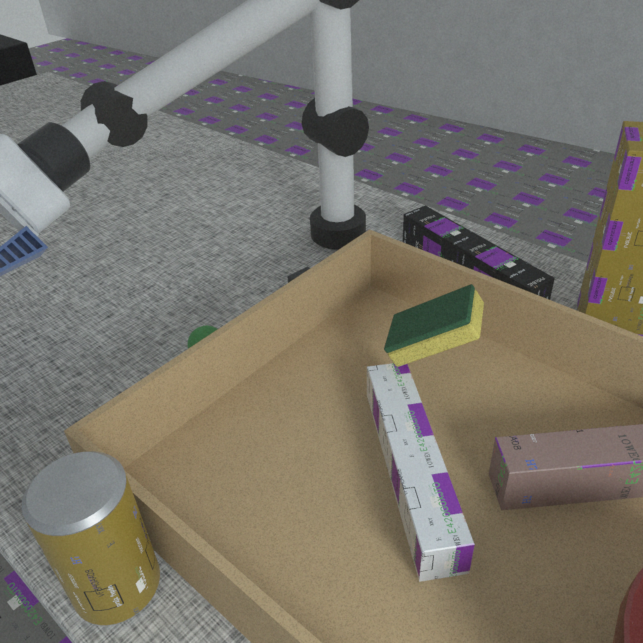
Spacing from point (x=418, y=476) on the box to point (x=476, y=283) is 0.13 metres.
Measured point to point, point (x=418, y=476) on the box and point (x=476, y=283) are 0.13 metres apart.
